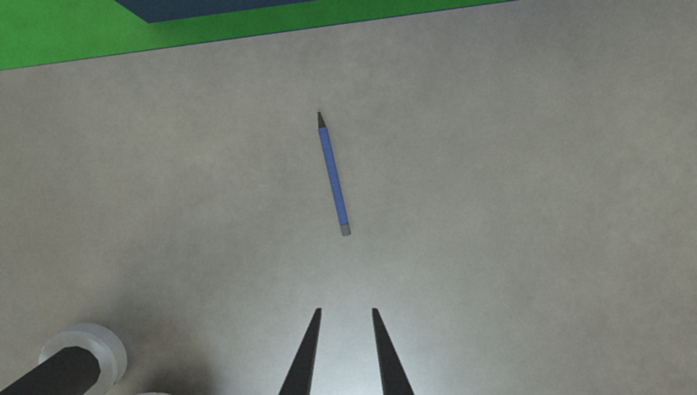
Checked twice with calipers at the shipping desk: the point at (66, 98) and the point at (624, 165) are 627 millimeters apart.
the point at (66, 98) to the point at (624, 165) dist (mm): 627
